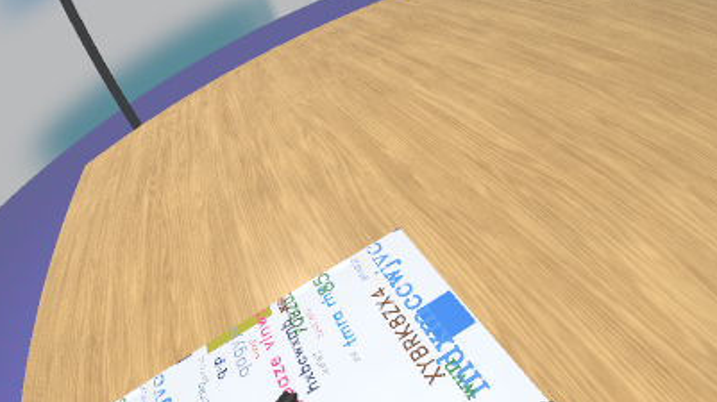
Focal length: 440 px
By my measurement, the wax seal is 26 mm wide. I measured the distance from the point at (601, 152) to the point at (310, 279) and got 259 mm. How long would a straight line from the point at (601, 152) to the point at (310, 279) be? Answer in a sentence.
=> You said it's 259 mm.
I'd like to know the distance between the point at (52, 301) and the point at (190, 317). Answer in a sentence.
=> I get 298 mm.
